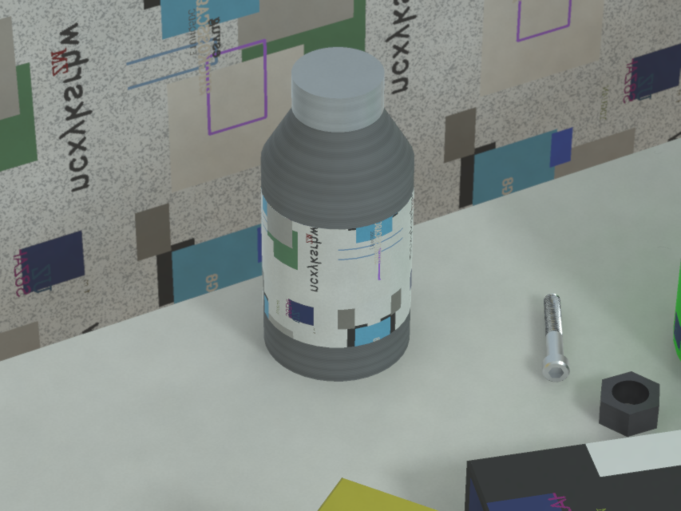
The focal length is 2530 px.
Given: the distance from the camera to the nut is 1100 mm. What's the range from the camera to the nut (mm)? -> 1100
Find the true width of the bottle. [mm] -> 65
